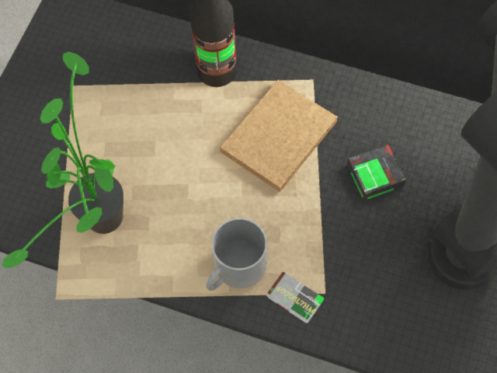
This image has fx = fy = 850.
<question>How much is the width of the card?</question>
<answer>5 centimeters</answer>
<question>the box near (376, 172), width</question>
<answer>8 centimeters</answer>
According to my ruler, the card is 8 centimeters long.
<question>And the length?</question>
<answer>8 centimeters</answer>
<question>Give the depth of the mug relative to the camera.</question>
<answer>140 centimeters</answer>
